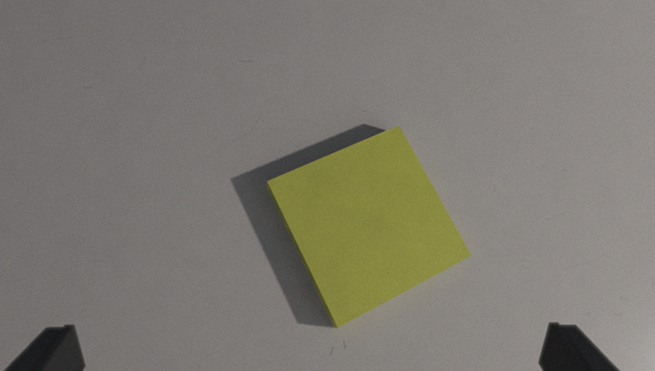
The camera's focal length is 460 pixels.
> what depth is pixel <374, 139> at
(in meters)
0.215 meters
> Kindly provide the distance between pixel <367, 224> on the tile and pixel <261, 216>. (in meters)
0.047 meters
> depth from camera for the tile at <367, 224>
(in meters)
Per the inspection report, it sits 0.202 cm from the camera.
About 0.202 meters, going by the photo. Is 0.202 cm a typo?
